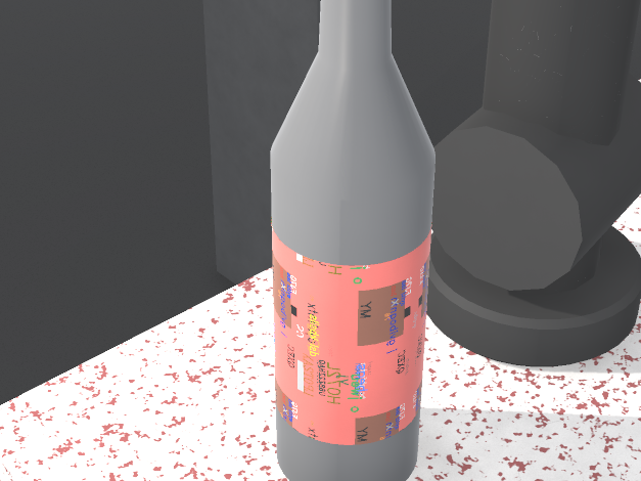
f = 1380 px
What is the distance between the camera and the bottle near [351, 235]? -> 61.5 cm
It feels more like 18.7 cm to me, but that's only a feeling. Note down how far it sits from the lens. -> 61.5 cm
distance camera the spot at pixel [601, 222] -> 75.4 cm
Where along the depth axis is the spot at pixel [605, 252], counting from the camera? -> 83.4 cm
